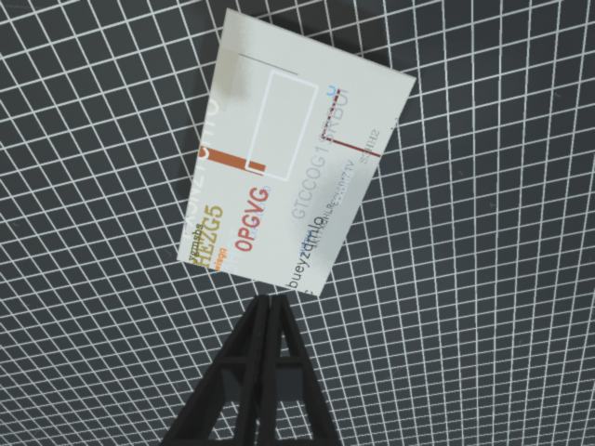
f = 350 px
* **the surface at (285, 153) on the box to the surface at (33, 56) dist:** 16.9 centimetres
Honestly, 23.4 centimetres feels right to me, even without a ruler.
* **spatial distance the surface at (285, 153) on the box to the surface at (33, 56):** 16.9 centimetres
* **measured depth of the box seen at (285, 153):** 18.3 centimetres
